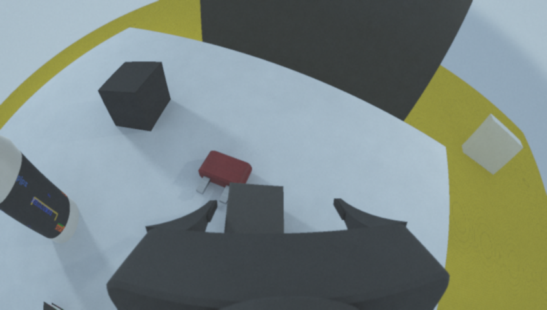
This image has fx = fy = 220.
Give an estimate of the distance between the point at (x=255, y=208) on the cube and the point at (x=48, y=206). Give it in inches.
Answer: Approximately 6.8 inches
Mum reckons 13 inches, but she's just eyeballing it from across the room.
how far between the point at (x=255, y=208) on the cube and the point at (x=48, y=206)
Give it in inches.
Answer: Approximately 6.8 inches
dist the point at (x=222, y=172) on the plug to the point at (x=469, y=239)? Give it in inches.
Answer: Approximately 76.6 inches
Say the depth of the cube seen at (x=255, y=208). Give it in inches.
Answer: Approximately 5.4 inches
